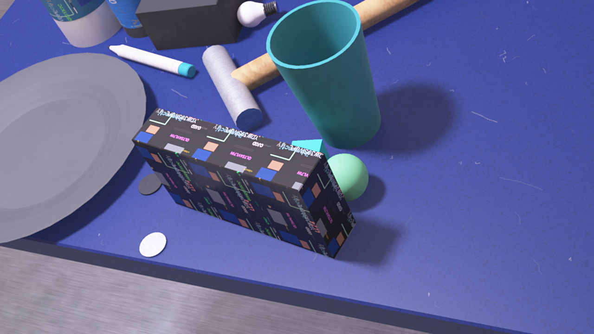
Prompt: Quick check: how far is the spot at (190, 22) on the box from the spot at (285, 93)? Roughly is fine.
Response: 0.14 meters

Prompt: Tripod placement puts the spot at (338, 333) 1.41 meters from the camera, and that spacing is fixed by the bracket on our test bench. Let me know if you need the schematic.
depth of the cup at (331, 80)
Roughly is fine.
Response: 0.66 meters

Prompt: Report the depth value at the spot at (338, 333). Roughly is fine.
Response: 1.41 meters

